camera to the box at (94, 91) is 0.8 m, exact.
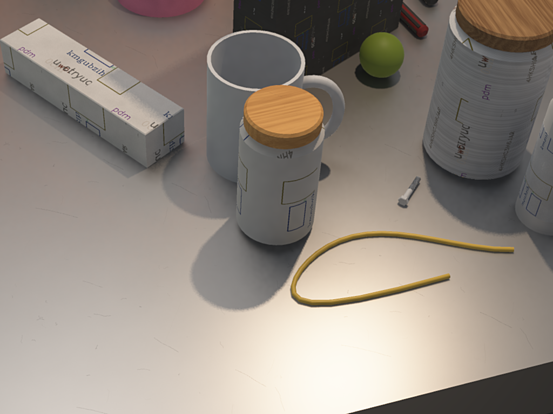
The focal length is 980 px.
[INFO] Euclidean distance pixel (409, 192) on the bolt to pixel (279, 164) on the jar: 0.151 m.
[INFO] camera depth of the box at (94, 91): 0.8 m.
